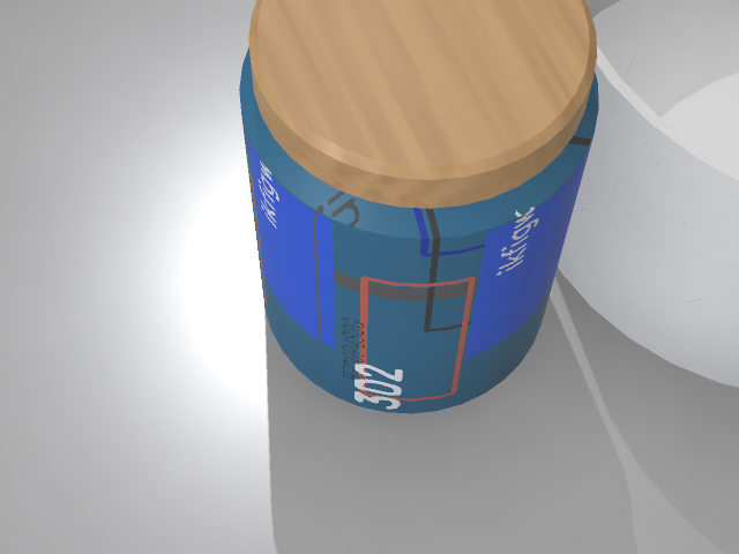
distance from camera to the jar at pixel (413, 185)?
About 27.1 centimeters

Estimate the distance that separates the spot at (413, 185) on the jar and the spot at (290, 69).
About 3.8 centimeters

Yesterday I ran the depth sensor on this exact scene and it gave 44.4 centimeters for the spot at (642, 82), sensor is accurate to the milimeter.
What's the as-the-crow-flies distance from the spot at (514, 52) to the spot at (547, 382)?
About 12.9 centimeters

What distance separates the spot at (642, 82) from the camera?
44.4 centimeters

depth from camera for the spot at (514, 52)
About 29.5 centimeters

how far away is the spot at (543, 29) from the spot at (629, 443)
About 14 centimeters

